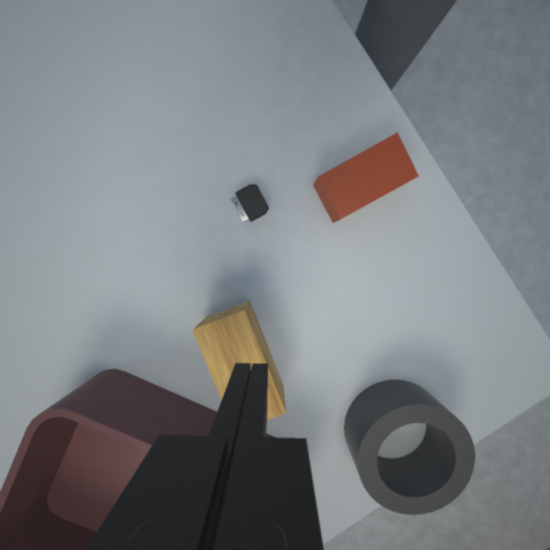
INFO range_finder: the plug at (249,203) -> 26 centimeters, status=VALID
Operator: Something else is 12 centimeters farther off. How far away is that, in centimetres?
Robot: 38
